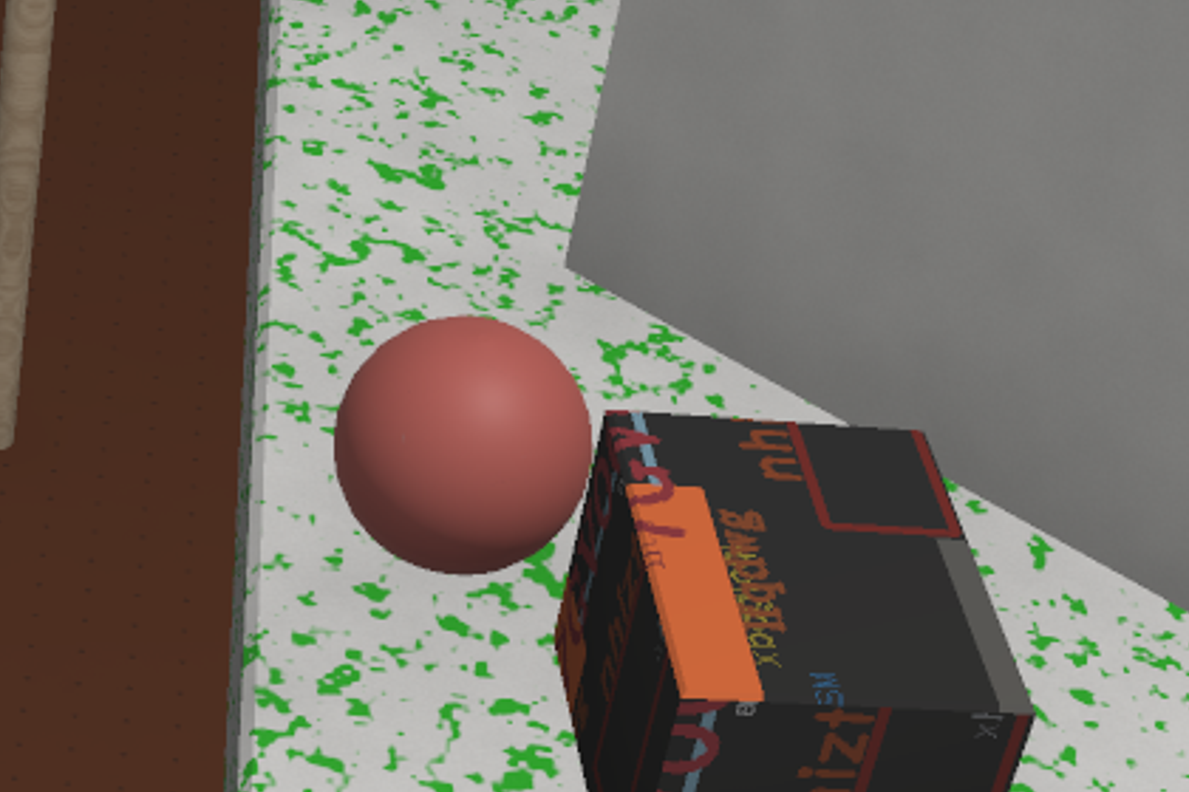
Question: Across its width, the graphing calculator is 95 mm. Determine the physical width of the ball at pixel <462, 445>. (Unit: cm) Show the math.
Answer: Distance from the camera ≈ 51.4 cm
Edge pixels: (335, 445), (590, 445)
Apparent span = 590 - 335 = 255 px
Focal length ≈ 3180 px
Real span = distance from the camera * apparent span / focal length = 51.4 * 255 / 3180 = 4.1 cm
